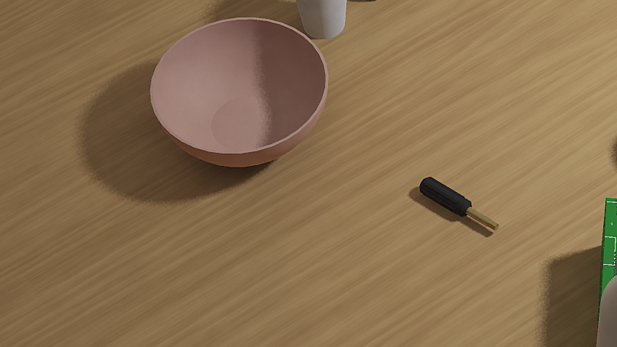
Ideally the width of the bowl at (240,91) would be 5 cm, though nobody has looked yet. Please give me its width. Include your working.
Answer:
Depth ≈ 180.9 cm
Edge pixels: (150, 92), (327, 92)
Size in the image = 327 - 150 = 177 px
Focal length ≈ 1710 px
Actual size = depth · size in the image / focal length = 180.9 · 177 / 1710 = 18.7 cm
